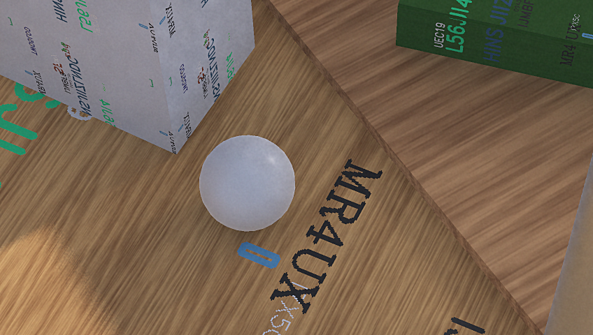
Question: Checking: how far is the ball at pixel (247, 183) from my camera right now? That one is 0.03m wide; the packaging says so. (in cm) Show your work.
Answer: Physical span ≈ 3.0 cm (your figure)
Edge pixels: (199, 183), (294, 183)
Span in pixels = 294 - 199 = 95 px
Focal length ≈ 1340 px
Distance from the camera = focal length × physical span / span in pixels = 1340 × 3.0 / 95 = 42.3 cm
